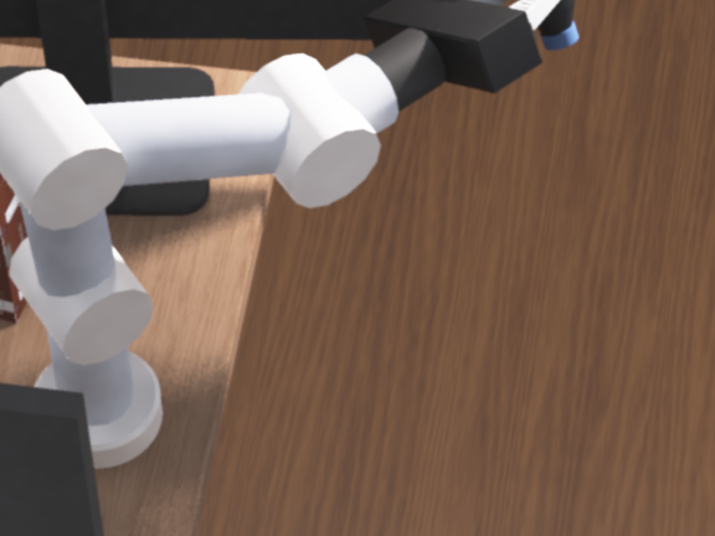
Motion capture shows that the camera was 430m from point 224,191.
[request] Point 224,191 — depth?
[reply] That 430m doesn't fit this picture. I'd estimate 2.8m.
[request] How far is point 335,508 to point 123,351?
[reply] 1.1m.
